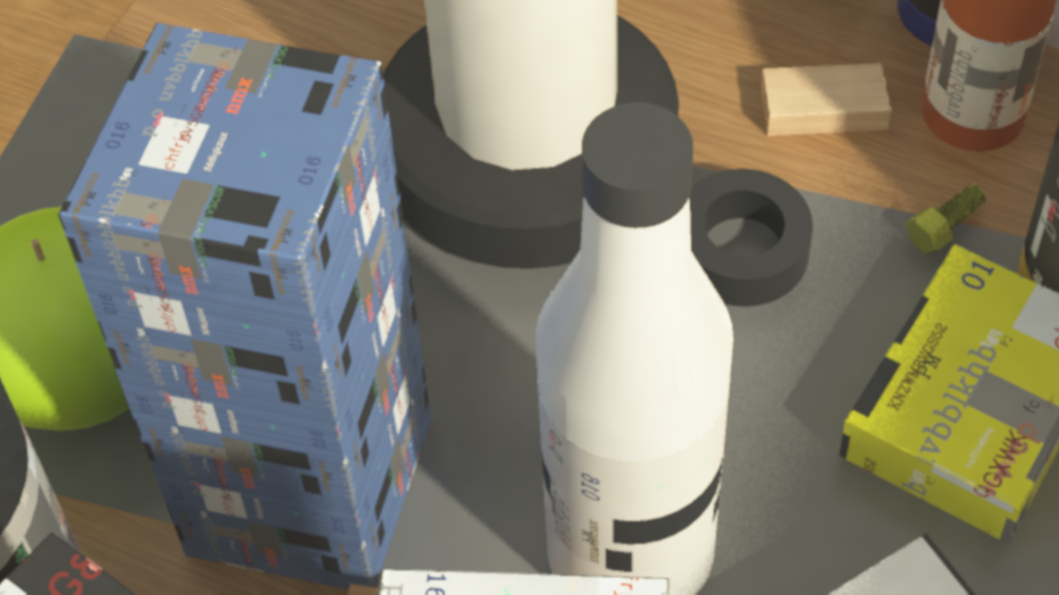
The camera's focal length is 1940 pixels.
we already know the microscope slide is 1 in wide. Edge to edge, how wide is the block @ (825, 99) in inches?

1.1

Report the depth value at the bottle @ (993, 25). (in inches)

29.7

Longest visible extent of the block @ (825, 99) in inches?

2.1

